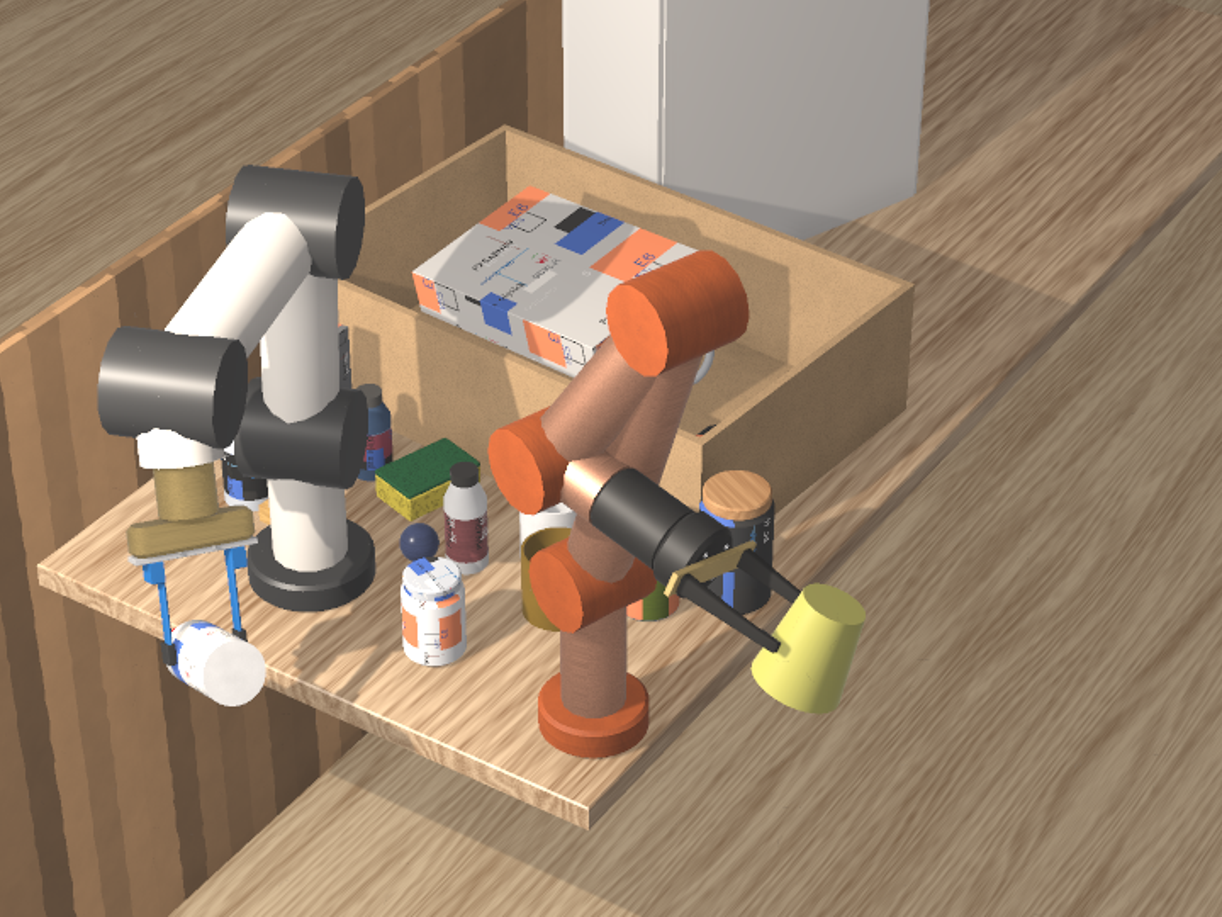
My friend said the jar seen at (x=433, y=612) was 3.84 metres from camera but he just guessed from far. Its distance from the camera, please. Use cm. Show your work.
Actual size ≈ 6.2 cm
Endpoints: (403, 613), (464, 610)
Size in the image = √((464 − 403)² + (613 − 610)²) = 61 px
Focal length ≈ 2900 px
Distance from the camera = focal length × actual size / size in the image = 2900 × 6.2 / 61 = 294.8 cm
